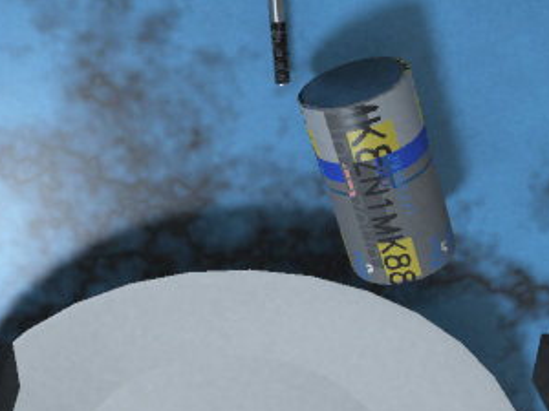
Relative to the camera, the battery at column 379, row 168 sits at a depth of 23.5 centimeters.
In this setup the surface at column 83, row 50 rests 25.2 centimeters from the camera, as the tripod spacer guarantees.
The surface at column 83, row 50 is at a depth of 25.2 centimeters.
